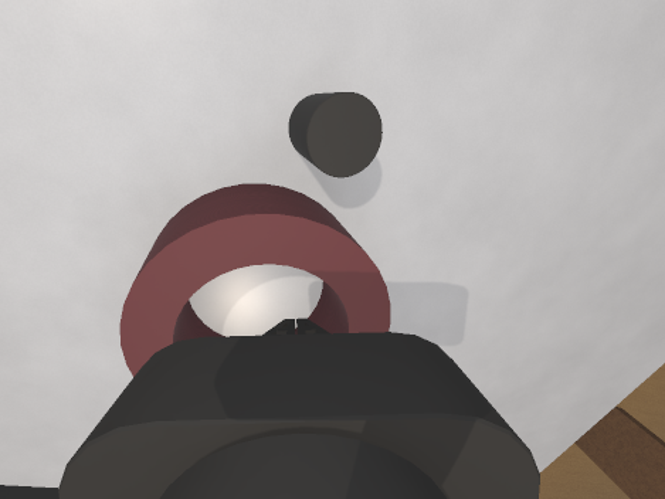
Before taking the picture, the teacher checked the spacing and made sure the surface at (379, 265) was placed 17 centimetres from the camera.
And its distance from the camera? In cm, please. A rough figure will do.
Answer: 17 centimetres
